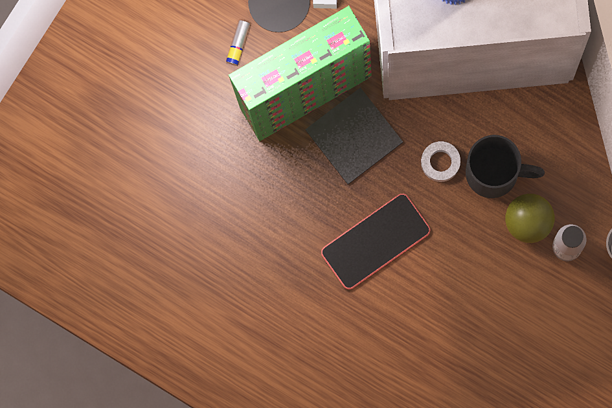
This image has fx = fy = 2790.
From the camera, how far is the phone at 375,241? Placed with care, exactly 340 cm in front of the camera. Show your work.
Distance = 340.0 cm, as given
There's nothing to calculate: the depth is 340.0 cm.
